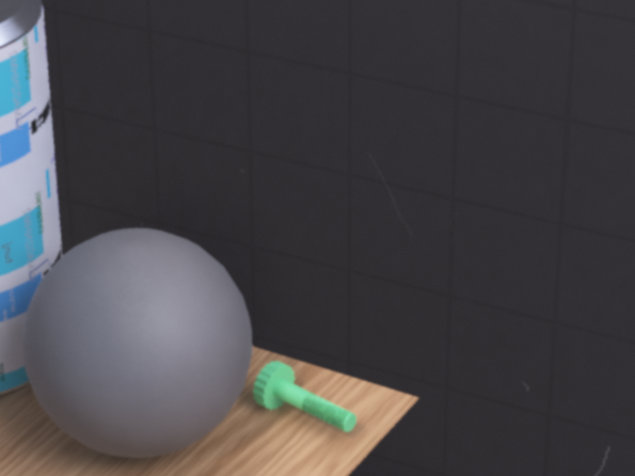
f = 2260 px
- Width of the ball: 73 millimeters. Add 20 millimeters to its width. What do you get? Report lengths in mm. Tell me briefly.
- That would be 93 millimeters.
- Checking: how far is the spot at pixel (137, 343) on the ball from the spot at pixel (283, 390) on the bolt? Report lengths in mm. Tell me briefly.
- 78 millimeters
